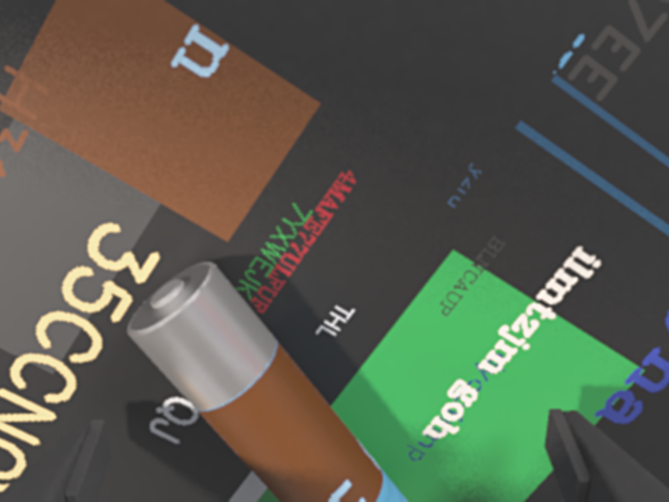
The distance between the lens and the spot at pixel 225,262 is 5.8 in.
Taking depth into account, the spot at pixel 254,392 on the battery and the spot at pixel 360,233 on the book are 1.3 in apart.
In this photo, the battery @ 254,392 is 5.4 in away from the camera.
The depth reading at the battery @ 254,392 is 5.4 in.
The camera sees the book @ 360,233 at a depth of 5.7 in.
